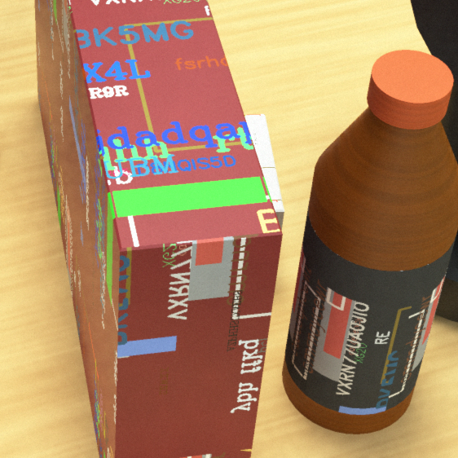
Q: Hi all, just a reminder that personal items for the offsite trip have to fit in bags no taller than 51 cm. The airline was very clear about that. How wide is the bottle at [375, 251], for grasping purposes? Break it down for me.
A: Distance: about 56.5 cm
Edges: (305, 229), (450, 253)
Span in pixels = sqrt((450 - 305)^2 + (253 - 229)^2) = 147 px
Focal length: about 1410 px
Actual span = distance * span in pixels / focal length = 56.5 * 147 / 1410 = 5.9 cm
